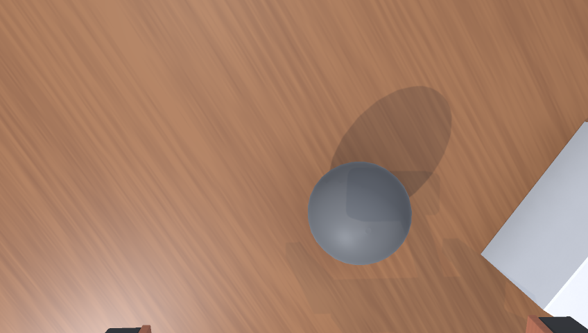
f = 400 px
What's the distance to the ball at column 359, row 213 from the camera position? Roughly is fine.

20 cm, roughly.

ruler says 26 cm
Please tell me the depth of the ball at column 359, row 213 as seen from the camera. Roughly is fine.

I'll go with the given 26 cm.

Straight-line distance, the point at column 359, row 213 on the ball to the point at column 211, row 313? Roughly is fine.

Straight line: 18 cm.

